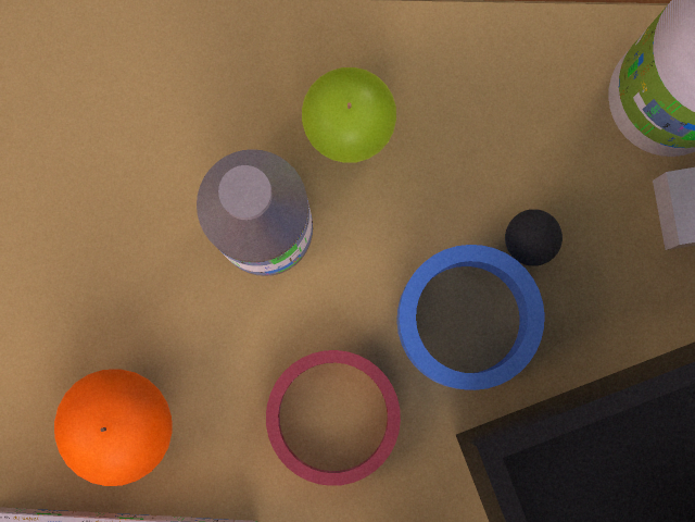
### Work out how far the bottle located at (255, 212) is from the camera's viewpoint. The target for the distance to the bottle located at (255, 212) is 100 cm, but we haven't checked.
approximately 84 cm

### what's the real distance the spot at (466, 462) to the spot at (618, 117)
approximately 26.6 cm

